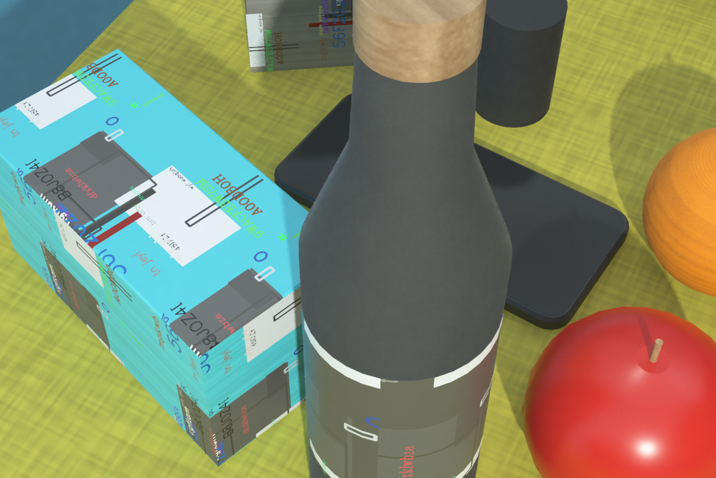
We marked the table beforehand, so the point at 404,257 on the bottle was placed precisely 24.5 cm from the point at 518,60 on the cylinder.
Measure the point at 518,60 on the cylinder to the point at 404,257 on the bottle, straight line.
24.5 cm
